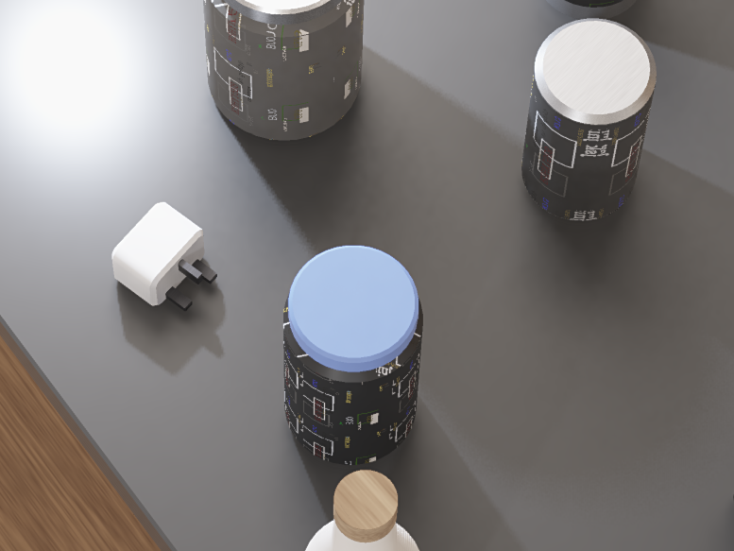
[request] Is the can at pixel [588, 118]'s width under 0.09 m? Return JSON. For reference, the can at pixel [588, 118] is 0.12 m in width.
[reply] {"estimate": false}
